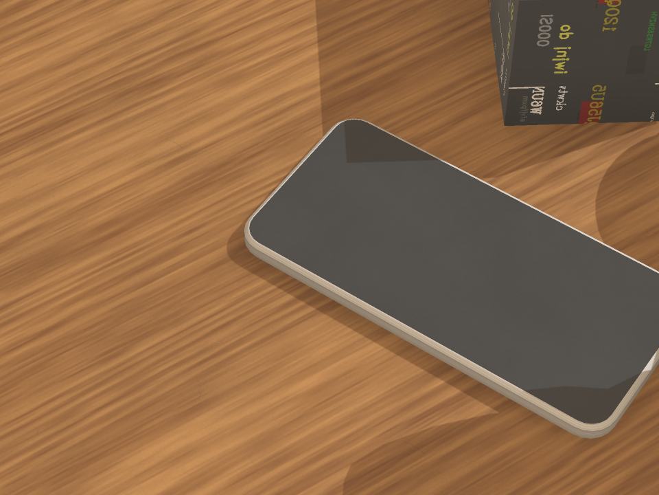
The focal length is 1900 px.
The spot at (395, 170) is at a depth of 739 mm.
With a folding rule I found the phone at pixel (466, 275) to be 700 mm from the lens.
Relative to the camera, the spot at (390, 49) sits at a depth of 781 mm.
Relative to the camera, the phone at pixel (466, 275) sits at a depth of 700 mm.
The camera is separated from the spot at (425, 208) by 719 mm.
